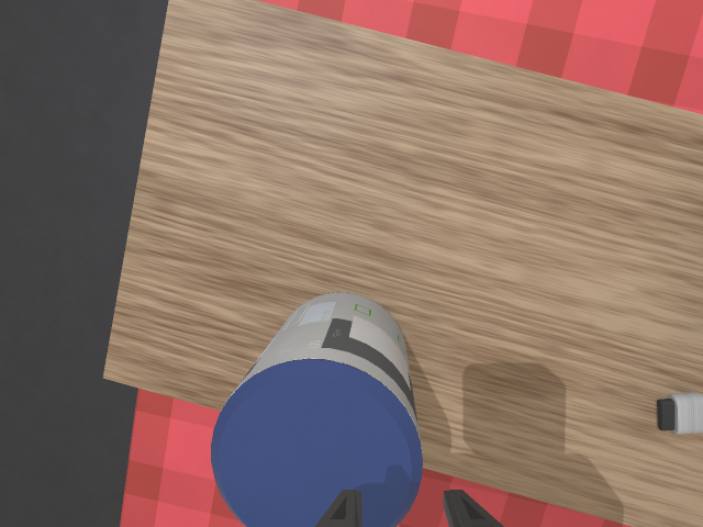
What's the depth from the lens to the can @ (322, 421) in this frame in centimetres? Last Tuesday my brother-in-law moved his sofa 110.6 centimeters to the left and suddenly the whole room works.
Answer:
14.6 centimeters
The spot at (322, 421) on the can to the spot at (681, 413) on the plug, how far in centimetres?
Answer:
21.3 centimeters
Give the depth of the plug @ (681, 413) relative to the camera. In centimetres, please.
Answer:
24 centimeters
